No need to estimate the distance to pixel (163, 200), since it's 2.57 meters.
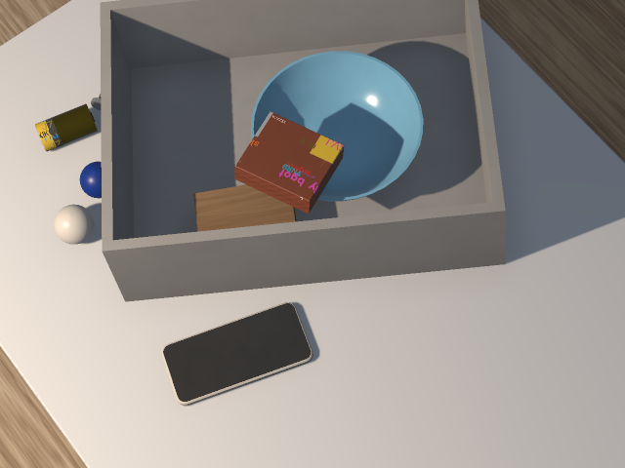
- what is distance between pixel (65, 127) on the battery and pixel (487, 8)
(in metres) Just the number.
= 1.06
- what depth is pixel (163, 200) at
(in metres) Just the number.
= 2.57
